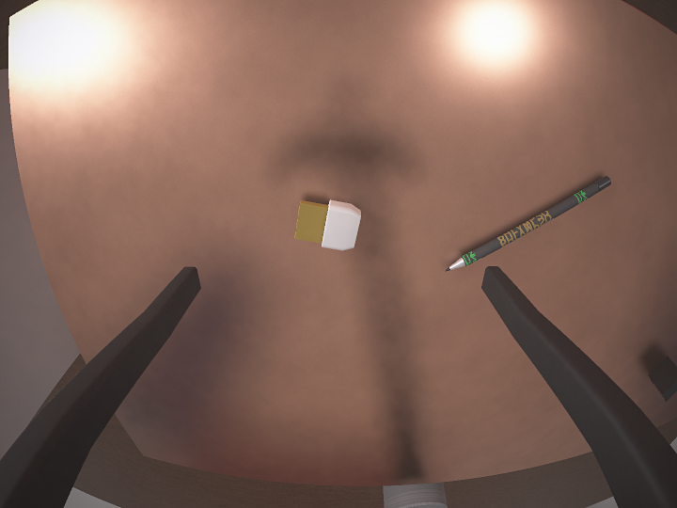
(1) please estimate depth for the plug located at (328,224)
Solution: Roughly 7.2 in from the viewpoint.
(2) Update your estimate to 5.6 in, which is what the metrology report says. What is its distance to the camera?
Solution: No need to estimate: it's 5.6 in.
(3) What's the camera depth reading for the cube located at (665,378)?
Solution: The depth is 7.6 in.
